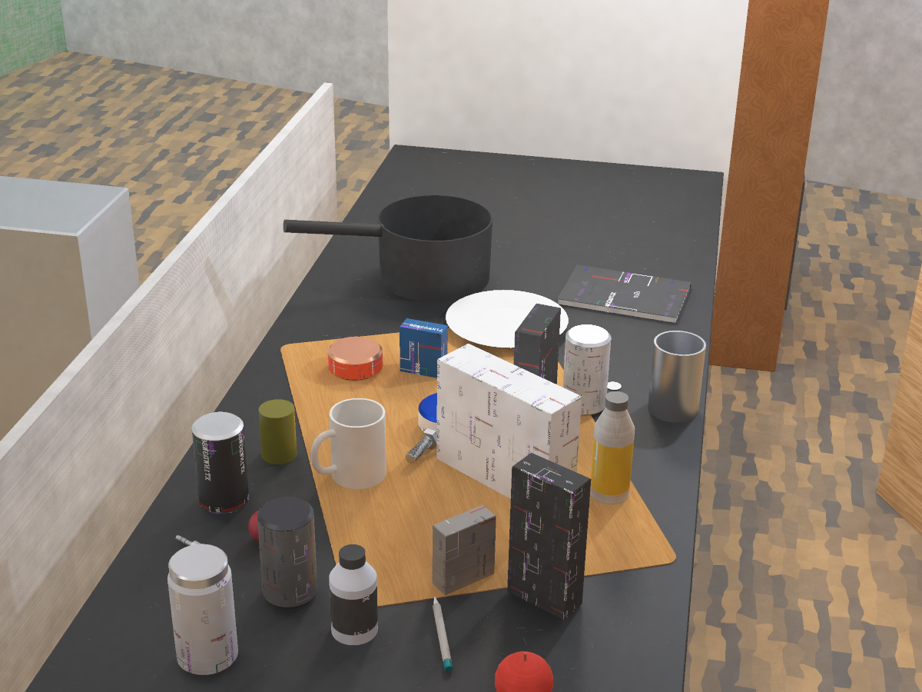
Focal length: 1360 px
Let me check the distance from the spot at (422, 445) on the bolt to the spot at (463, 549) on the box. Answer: 0.3 metres
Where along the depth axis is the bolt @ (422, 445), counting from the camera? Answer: 1.91 metres
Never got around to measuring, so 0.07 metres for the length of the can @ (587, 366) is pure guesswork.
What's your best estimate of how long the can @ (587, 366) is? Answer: 0.13 metres
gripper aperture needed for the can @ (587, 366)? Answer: 0.06 metres
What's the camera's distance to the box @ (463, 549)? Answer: 1.64 metres
